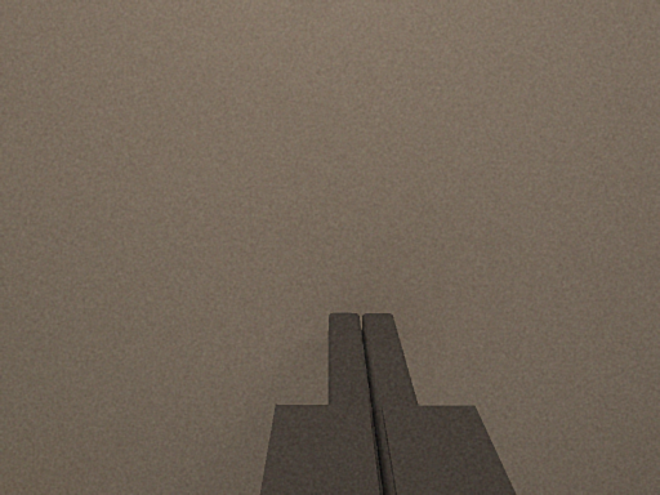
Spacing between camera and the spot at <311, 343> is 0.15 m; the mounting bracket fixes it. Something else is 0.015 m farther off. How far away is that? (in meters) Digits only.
0.165

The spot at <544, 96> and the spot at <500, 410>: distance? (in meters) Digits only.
0.098

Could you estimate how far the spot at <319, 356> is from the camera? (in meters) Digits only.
0.151

